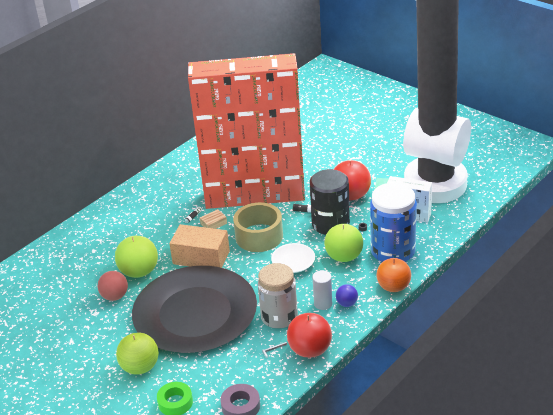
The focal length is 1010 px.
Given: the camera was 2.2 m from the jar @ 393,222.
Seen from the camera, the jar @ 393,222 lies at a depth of 2.2 m.
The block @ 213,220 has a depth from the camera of 2.42 m.
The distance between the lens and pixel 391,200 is 2.2 m.
